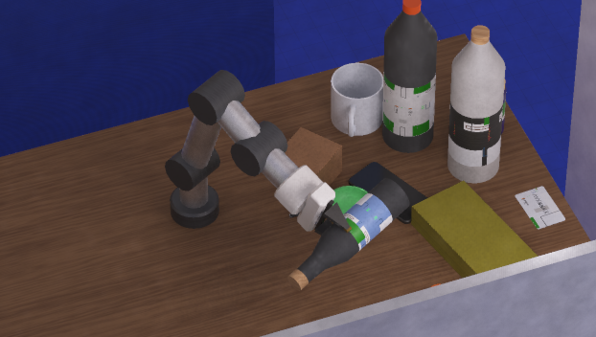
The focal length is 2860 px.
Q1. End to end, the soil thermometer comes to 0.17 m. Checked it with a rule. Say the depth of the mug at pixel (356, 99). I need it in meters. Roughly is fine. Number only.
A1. 4.9

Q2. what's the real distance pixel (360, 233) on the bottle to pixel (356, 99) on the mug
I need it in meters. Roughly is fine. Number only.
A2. 0.4

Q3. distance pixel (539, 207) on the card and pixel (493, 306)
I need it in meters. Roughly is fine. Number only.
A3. 0.7

